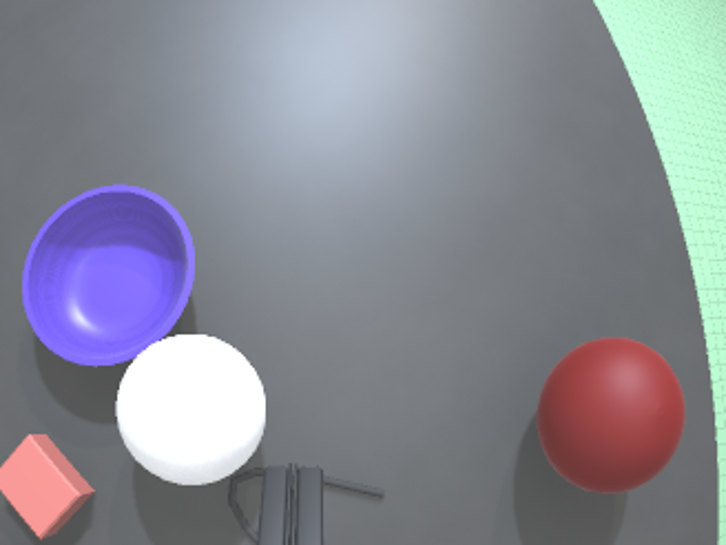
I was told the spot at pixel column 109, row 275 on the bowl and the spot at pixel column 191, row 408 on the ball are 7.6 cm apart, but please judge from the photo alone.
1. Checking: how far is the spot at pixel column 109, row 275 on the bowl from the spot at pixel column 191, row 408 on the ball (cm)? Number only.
9.6
